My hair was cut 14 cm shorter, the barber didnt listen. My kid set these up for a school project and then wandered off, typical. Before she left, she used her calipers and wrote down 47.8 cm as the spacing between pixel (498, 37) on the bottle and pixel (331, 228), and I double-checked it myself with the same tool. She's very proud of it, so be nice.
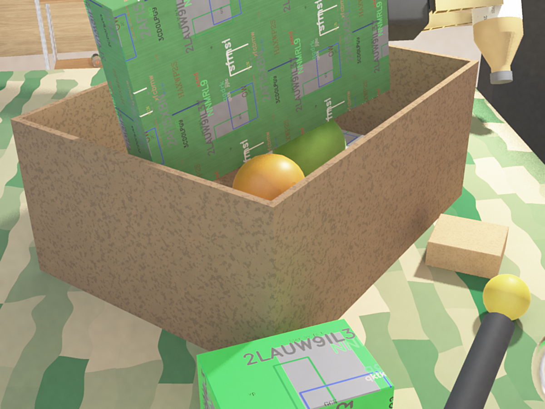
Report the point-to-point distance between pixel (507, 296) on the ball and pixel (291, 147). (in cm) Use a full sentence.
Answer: From pixel (507, 296) on the ball to pixel (291, 147) it is 22.8 cm.
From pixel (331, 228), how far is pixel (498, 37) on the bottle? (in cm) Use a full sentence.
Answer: Measured point to point, pixel (498, 37) on the bottle and pixel (331, 228) are 47.8 cm apart.
